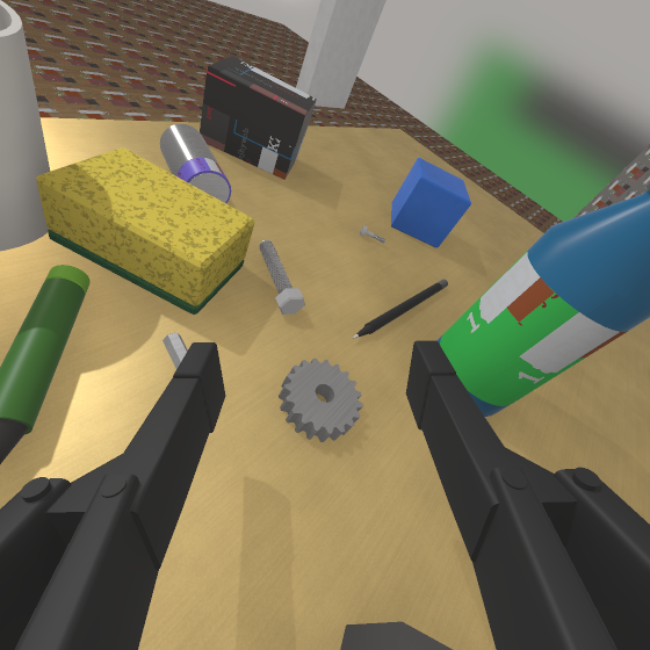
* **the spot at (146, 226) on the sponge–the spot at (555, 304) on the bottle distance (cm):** 19.7
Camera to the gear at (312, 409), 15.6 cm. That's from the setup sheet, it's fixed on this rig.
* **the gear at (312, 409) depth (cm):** 15.6
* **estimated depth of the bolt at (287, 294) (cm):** 19.2
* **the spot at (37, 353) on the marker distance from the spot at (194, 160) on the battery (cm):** 14.8
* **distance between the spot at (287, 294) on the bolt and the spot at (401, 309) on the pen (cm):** 8.7
